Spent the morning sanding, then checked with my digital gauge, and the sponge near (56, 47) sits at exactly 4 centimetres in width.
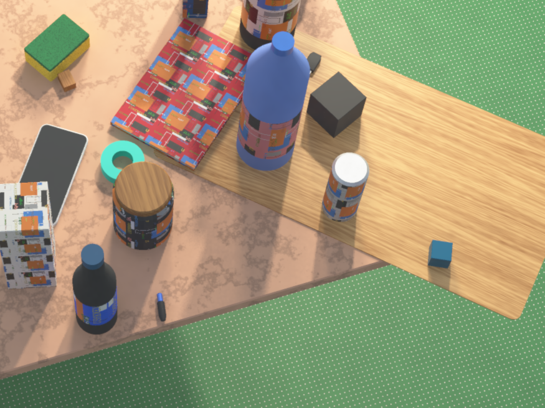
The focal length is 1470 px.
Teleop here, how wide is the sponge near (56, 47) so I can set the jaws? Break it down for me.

True size ≈ 4.0 cm (from the question)
There's nothing to calculate: the width is 4.0 cm.
